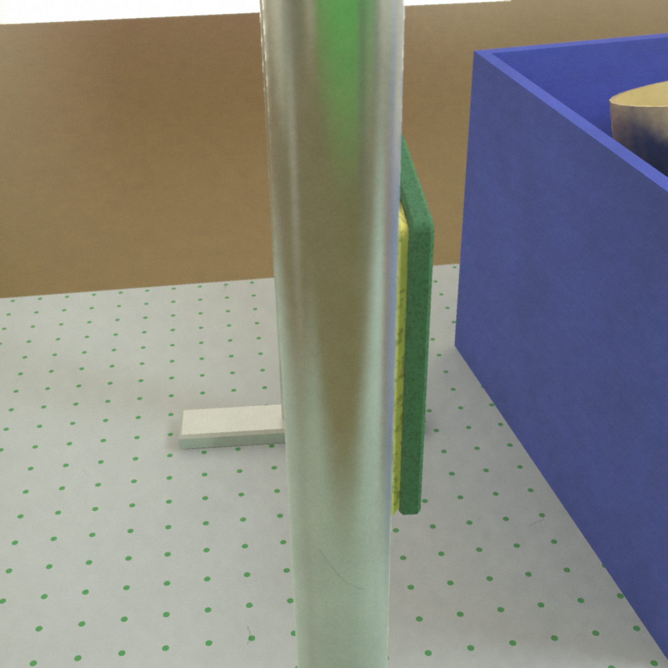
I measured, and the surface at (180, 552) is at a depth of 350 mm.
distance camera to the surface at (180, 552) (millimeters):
350
